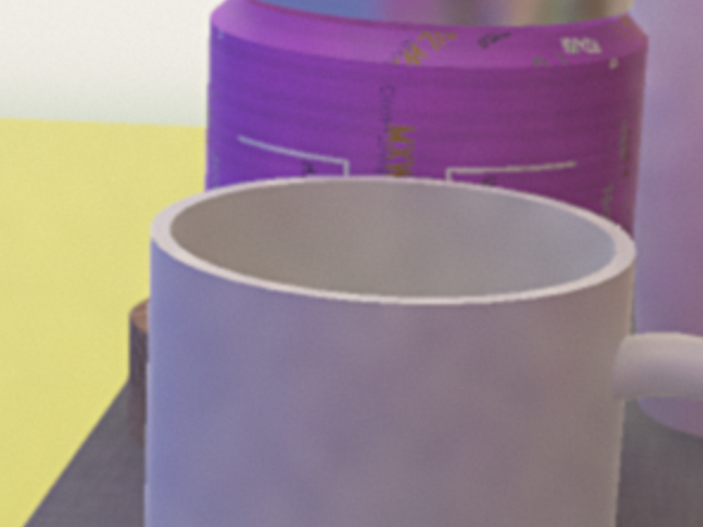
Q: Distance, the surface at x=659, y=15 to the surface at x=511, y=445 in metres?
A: 0.205 m
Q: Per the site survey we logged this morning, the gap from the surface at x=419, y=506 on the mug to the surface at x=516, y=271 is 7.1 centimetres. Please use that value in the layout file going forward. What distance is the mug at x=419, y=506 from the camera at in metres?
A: 0.349 m
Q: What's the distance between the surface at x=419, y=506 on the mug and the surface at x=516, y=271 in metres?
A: 0.071 m
